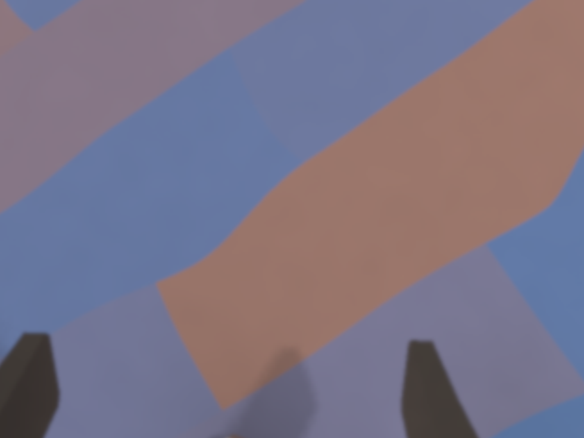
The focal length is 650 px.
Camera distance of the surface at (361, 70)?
roughly 7 in
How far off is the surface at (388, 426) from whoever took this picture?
roughly 6.3 in
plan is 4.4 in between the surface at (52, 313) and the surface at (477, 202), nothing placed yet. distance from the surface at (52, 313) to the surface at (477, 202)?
roughly 4.6 in
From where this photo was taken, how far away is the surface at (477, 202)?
roughly 6.6 in
